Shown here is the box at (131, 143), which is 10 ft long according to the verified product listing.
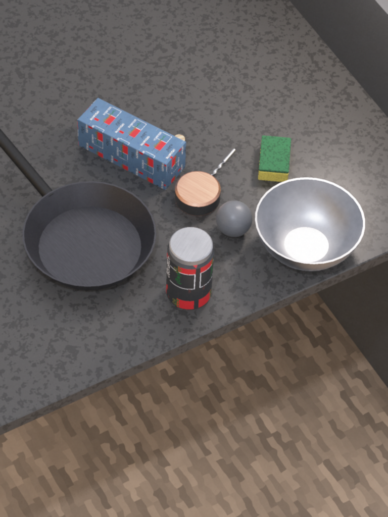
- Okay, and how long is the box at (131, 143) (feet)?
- About 0.7 ft, going by the photo. Is 10 ft a typo?
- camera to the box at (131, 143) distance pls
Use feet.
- 9.4 ft.
